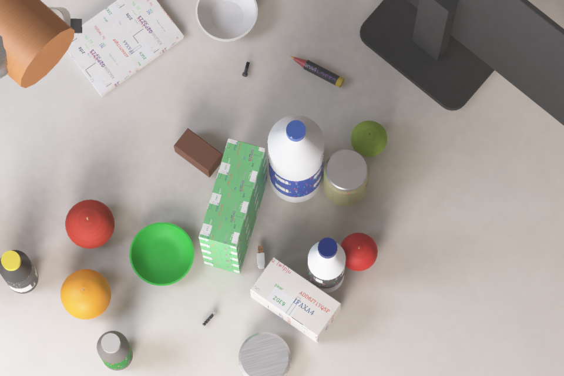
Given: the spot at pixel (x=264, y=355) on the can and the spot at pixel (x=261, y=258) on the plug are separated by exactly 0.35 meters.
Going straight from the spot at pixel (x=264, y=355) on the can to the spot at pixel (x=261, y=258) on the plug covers 0.35 meters.
